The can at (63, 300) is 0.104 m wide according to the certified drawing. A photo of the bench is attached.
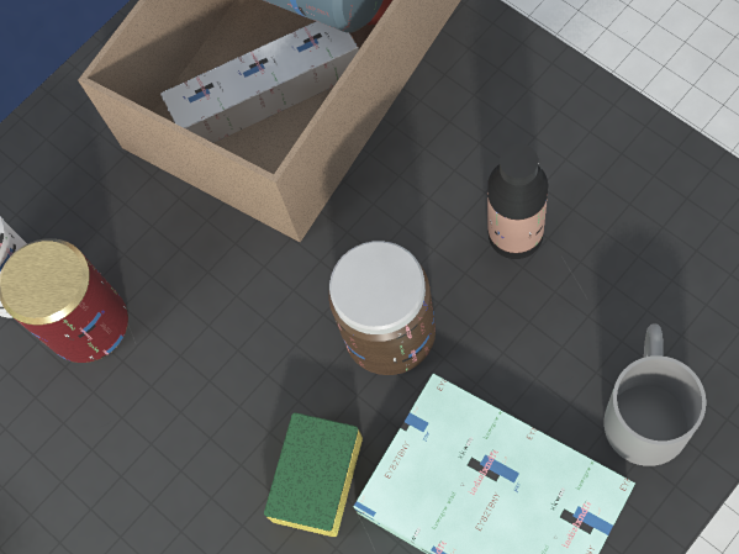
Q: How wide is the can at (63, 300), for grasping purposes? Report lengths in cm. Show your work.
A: Physical span = 10.4 cm (as stated)
Answer: 10.4 cm
